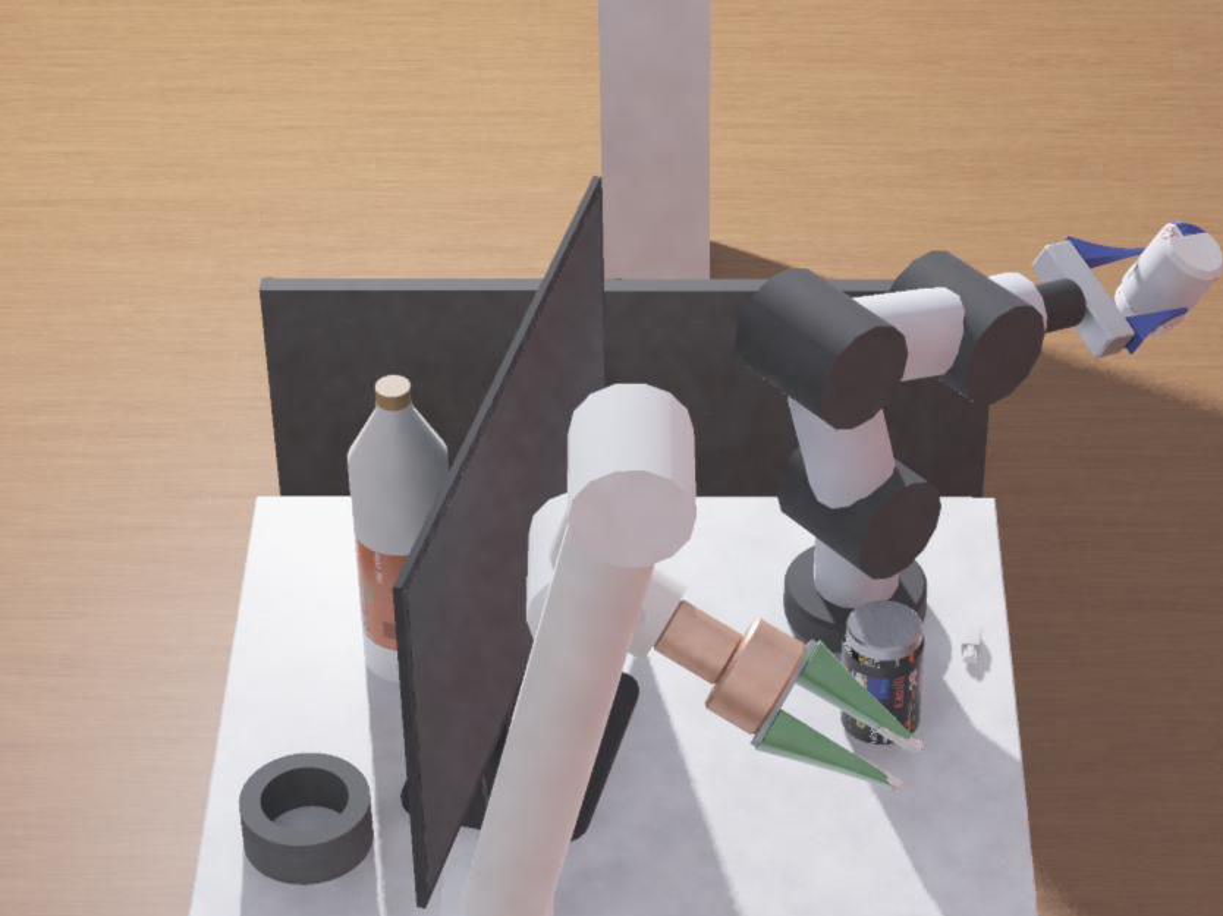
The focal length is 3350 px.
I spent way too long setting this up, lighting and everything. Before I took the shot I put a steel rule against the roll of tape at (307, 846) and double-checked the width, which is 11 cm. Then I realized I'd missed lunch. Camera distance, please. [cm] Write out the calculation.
Physical span ≈ 11.0 cm (as stated)
Endpoints: (240, 824), (372, 812)
Span in the image = √((372 - 240)² + (824 - 812)²) = 133 px
Depth = focal length × physical span / span in the image = 3350 × 11.0 / 133 = 277.1 cm
